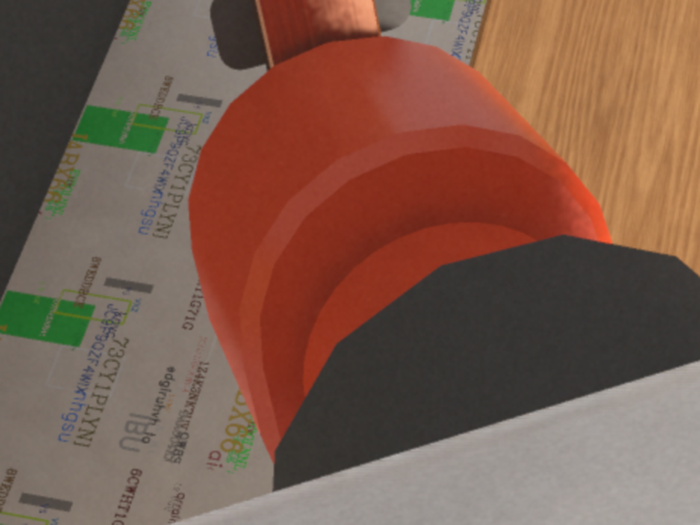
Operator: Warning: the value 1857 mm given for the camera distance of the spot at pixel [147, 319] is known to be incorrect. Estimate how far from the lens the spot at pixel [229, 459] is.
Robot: The camera is separated from the spot at pixel [229, 459] by 1349 mm.
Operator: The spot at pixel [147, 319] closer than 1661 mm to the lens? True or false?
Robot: true
